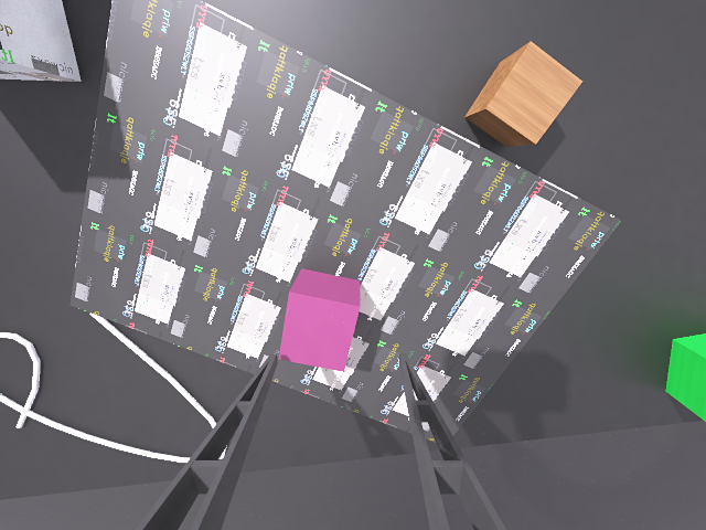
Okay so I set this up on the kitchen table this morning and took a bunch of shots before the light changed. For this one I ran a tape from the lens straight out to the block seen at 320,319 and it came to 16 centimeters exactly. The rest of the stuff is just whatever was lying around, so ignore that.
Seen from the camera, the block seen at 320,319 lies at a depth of 16 centimeters.
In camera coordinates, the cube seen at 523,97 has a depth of 14 centimeters.
